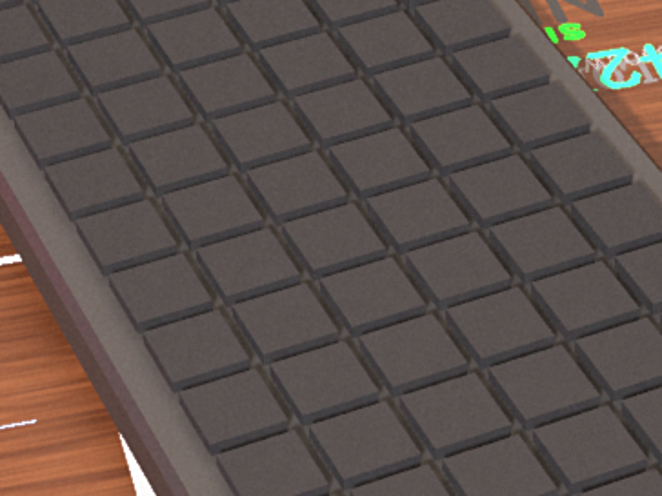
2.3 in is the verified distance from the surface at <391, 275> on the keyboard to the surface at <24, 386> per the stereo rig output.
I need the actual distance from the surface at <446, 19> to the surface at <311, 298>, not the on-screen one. 2.9 in
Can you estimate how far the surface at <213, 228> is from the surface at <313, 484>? 2.3 in
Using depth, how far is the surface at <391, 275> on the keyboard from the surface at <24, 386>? 2.3 in
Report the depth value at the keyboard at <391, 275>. 18.2 in
